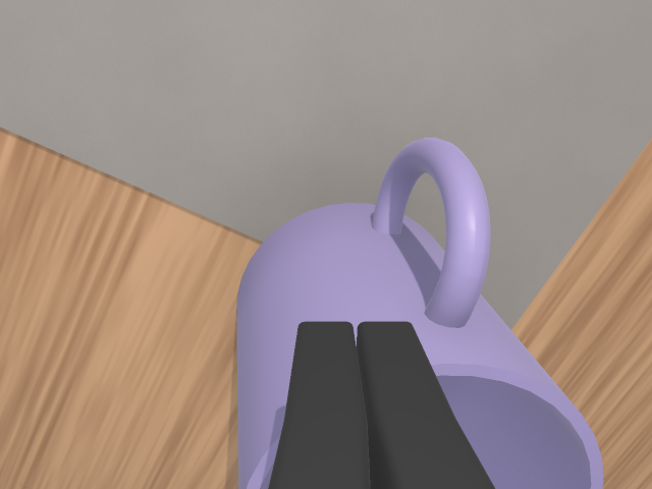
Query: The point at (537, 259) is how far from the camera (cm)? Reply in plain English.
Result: The point at (537, 259) has a depth from the camera of 23.9 cm.
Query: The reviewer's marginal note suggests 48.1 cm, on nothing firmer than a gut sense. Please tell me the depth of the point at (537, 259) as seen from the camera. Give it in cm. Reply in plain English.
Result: The camera is separated from the point at (537, 259) by 23.9 cm.
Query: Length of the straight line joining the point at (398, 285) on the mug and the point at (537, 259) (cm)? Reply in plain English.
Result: A string stretched from the point at (398, 285) on the mug to the point at (537, 259) would measure 10.7 cm.
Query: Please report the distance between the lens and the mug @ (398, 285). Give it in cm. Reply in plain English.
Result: The mug @ (398, 285) has a depth from the camera of 15.5 cm.
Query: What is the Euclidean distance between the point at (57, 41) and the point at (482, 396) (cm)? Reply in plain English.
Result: Between the point at (57, 41) and the point at (482, 396), the distance is 18.4 cm.
